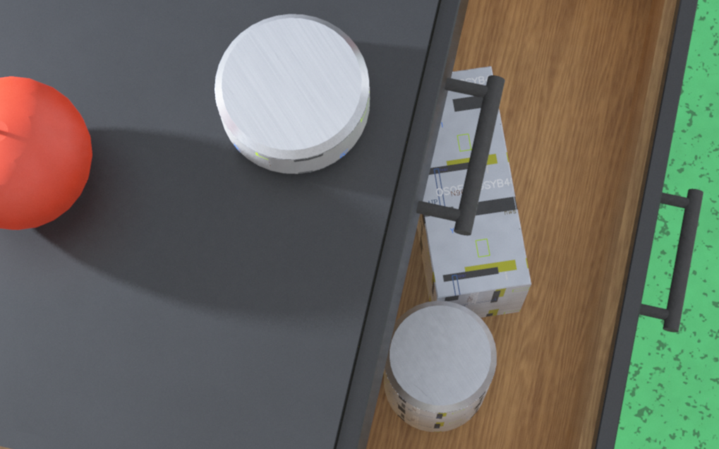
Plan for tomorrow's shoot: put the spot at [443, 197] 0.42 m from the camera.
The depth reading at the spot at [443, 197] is 1.01 m.
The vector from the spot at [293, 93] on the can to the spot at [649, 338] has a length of 1.21 m.
